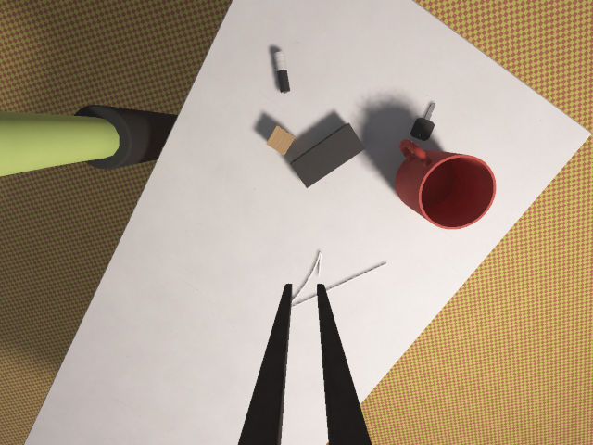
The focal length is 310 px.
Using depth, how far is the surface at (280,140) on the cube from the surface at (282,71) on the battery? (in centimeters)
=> 9.1 cm
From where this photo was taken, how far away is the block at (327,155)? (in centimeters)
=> 43.5 cm
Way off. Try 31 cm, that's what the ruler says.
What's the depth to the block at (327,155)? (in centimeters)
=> 31 cm
